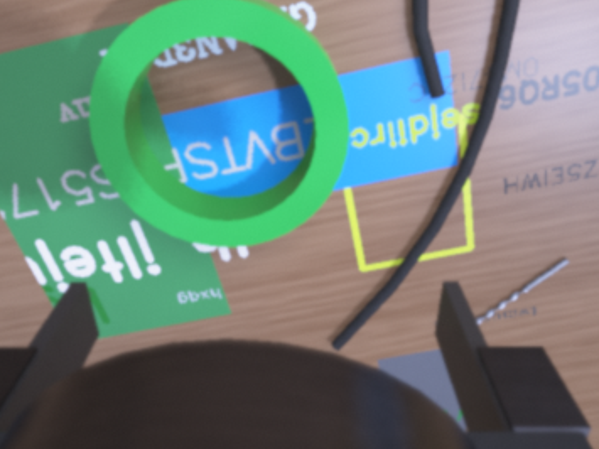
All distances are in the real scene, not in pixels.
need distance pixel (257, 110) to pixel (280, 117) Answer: roughly 0.4 inches
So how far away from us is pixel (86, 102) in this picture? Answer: roughly 8.5 inches
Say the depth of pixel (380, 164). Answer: roughly 9.1 inches
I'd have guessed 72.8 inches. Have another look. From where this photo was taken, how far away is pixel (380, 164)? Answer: roughly 9.1 inches
